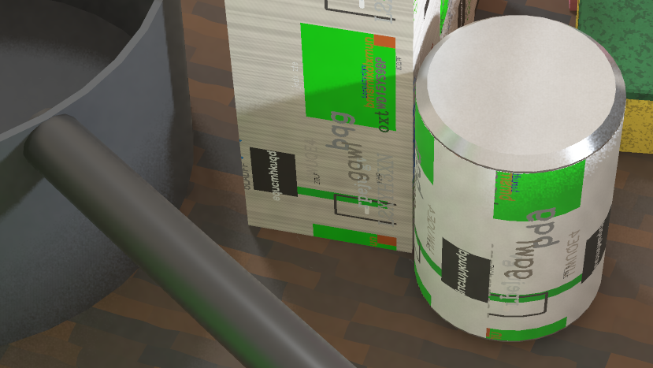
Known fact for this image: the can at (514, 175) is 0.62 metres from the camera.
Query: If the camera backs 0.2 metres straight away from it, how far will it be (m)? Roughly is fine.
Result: 0.82
